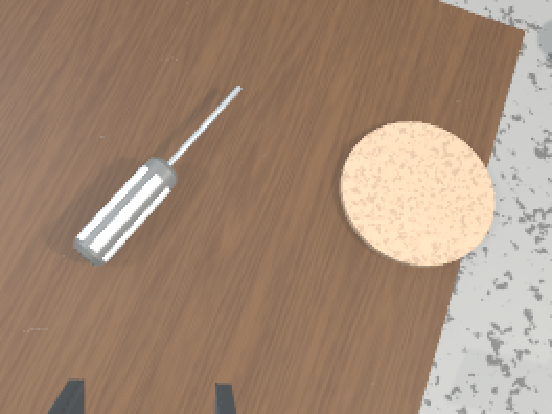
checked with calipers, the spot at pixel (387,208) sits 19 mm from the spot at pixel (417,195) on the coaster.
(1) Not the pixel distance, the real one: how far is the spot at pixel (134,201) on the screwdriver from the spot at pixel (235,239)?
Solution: 59 mm
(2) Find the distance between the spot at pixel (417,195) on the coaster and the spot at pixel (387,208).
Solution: 19 mm
